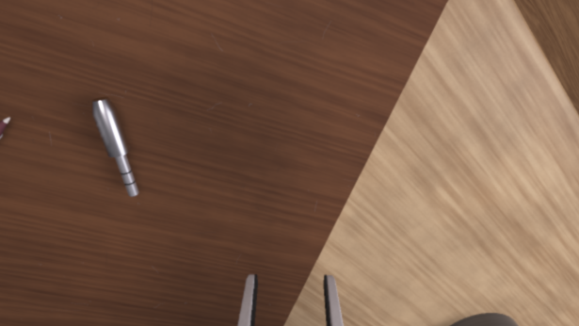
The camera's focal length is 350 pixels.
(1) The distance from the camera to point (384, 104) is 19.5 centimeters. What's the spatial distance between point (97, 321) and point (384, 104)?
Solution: 24.5 centimeters
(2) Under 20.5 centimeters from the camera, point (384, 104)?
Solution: yes
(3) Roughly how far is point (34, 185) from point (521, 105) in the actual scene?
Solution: 28.4 centimeters
